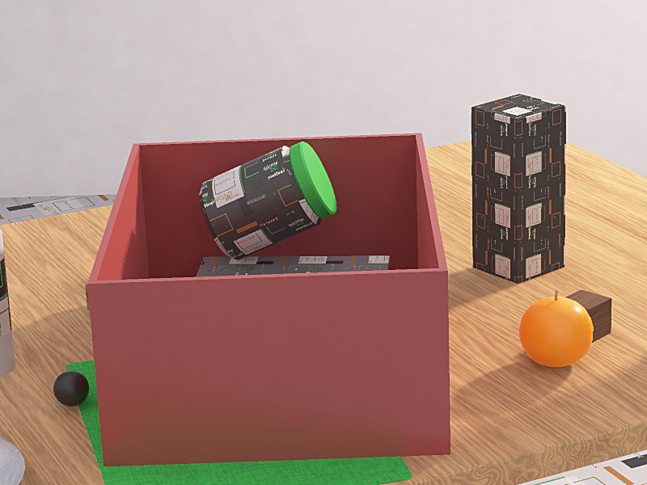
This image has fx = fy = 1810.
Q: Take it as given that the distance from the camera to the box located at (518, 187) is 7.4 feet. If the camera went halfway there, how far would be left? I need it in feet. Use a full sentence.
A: Going by the figure you gave, it's 3.7 feet.
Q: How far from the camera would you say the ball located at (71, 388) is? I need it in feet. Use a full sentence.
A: The range from the camera to the ball located at (71, 388) is 6.5 feet.
